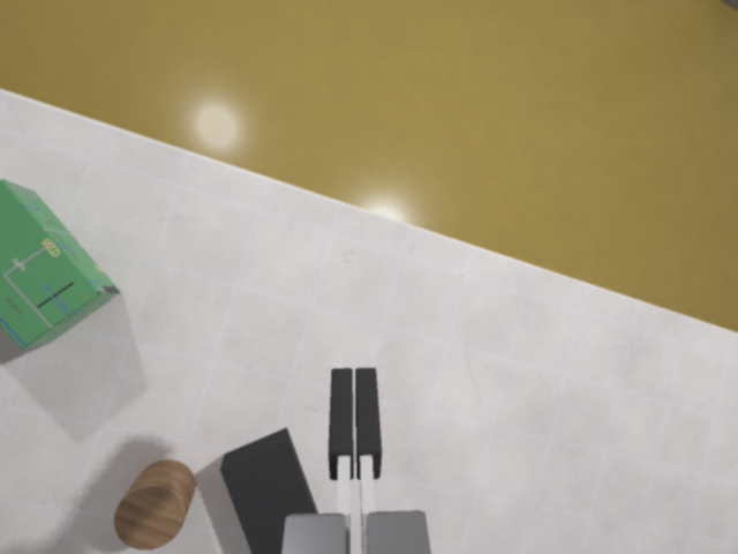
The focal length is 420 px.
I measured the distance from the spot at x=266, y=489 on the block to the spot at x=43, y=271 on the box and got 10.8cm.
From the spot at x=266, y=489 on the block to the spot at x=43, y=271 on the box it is 10.8cm.
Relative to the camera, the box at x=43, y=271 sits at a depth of 13.6cm.
